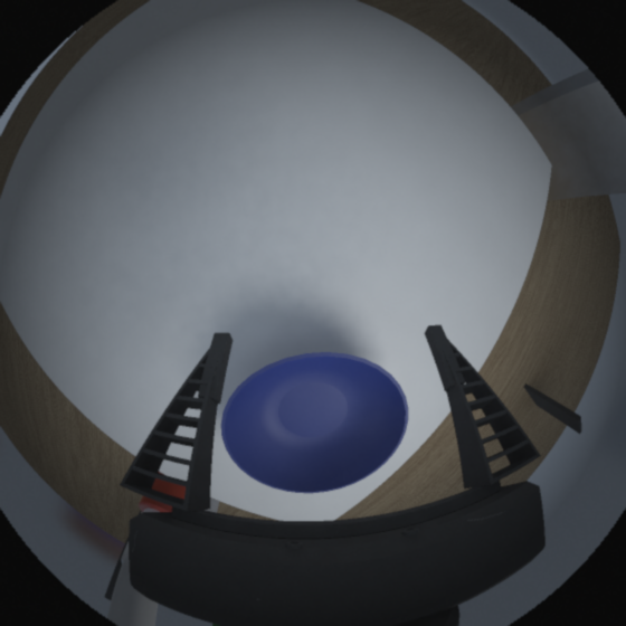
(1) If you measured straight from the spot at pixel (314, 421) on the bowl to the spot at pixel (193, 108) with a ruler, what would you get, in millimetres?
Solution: 342
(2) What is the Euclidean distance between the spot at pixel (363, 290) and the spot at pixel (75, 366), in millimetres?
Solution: 362
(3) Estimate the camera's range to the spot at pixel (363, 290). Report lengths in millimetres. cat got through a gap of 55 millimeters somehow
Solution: 195
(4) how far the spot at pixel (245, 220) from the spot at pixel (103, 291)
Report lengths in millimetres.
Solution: 170
